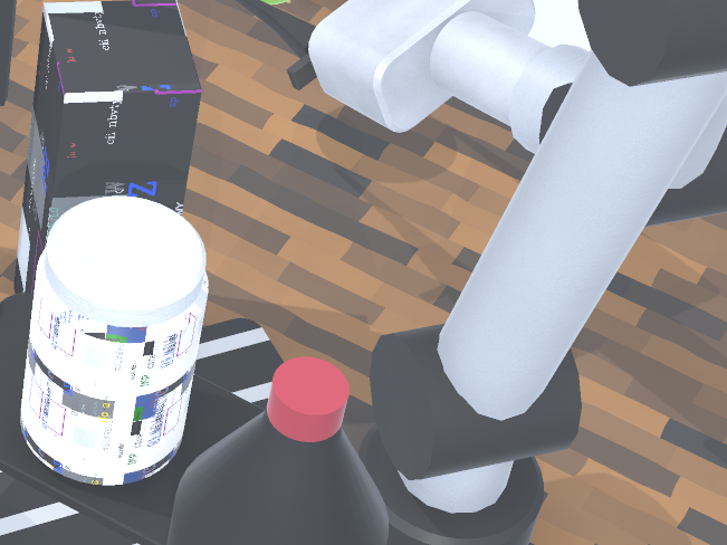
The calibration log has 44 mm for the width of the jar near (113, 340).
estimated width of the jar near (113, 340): 44 mm
